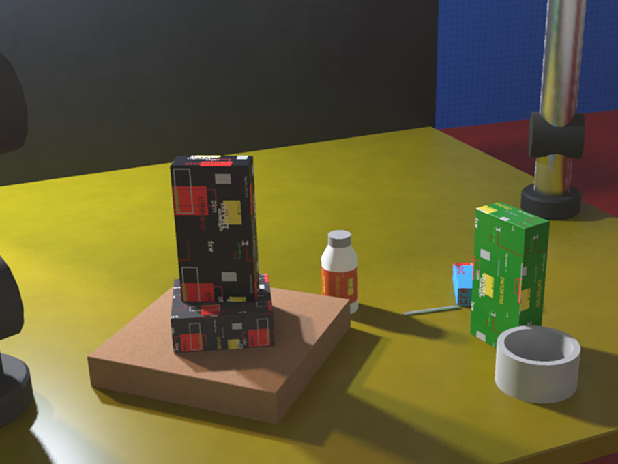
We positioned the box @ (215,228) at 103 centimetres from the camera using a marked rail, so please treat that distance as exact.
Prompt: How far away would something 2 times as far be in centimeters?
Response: 206cm

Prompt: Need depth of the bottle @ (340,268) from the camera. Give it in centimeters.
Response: about 118.1cm

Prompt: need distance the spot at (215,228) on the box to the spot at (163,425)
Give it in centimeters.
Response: about 22.3cm

